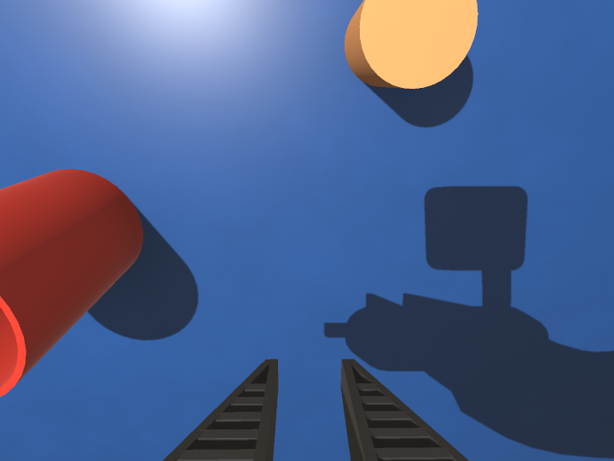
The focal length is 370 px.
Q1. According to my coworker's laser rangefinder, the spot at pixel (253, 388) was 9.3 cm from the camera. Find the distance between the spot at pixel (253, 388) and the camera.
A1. 9.3 cm

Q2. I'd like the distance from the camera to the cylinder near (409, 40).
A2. 13.7 cm

